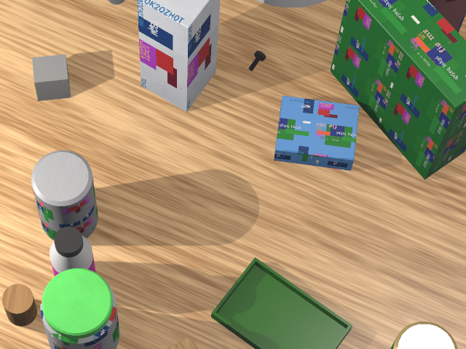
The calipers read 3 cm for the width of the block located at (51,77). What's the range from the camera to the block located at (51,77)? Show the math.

Actual size = 3.0 cm, as given
Endpoints: (34, 79), (68, 75)
Apparent size = √((68 − 34)² + (79 − 75)²) = 34 px
Focal length ≈ 1320 px
Depth = focal length × actual size / apparent size = 1320 × 3.0 / 34 = 116.5 cm
